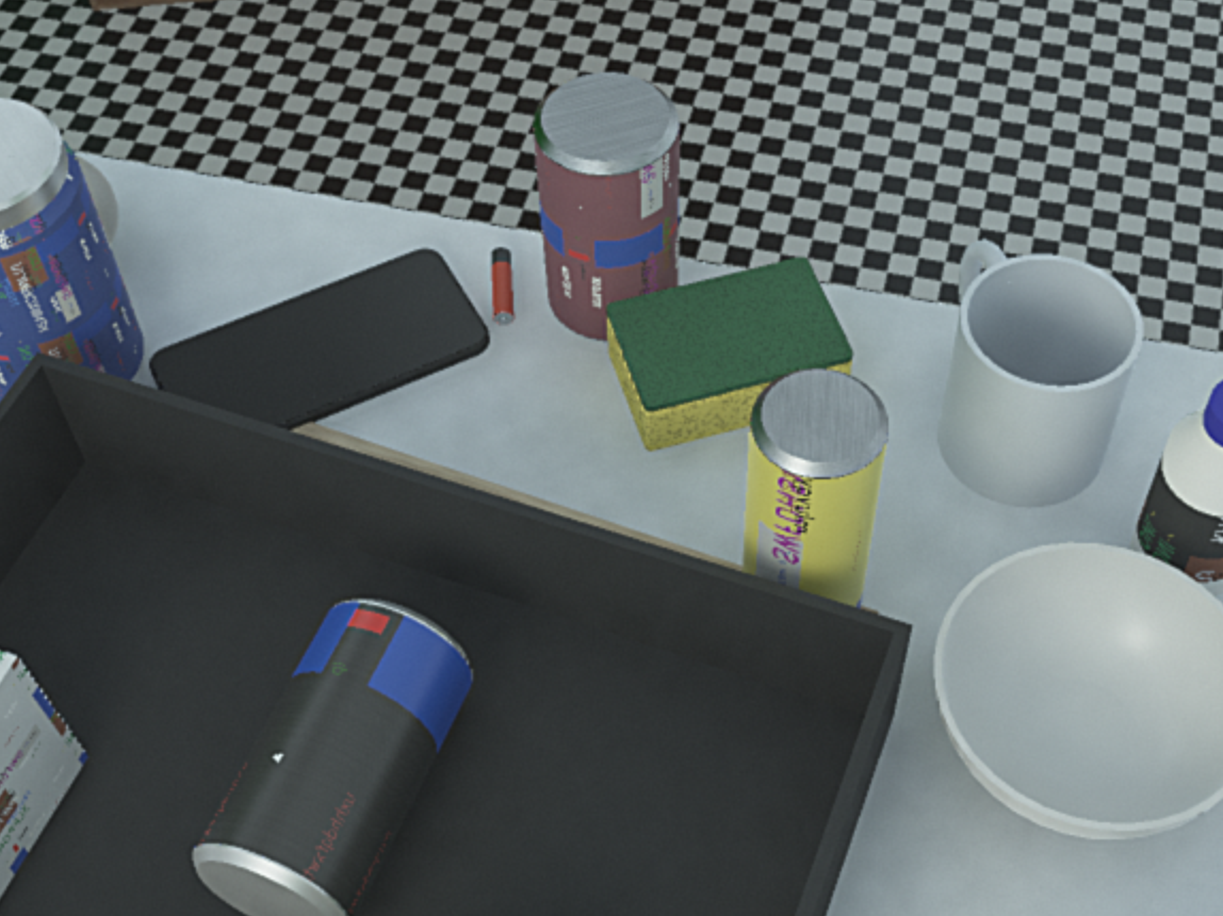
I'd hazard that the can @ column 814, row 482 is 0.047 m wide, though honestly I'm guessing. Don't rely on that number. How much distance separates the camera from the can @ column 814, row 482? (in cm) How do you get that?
Real size ≈ 5.0 cm
Edge pixels: (748, 473), (876, 493)
Apparent size = √((876 - 748)² + (493 - 473)²) = 130 px
Focal length ≈ 1780 px
Depth = focal length · real size / apparent size = 1780 · 5.0 / 130 = 68.5 cm
